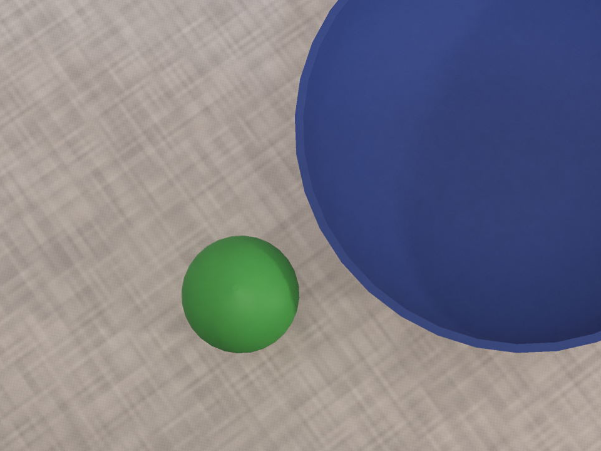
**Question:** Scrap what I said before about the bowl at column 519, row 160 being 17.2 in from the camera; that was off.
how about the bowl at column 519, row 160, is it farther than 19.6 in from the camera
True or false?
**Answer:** False.

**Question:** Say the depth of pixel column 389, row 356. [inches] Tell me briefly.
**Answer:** I'd estimate 15.3 in.

